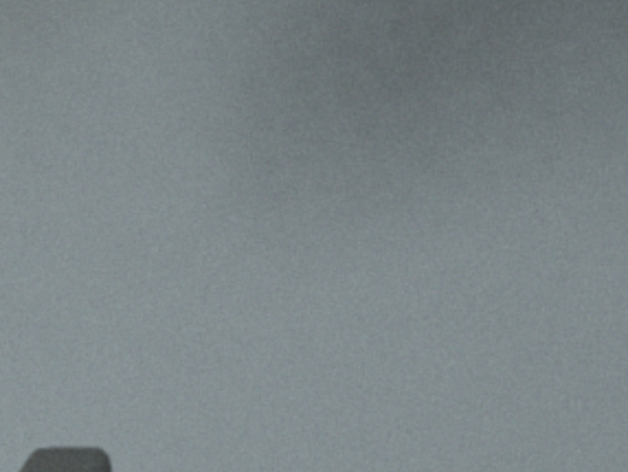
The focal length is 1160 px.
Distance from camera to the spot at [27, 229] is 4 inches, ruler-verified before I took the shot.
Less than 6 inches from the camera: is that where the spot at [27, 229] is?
Yes
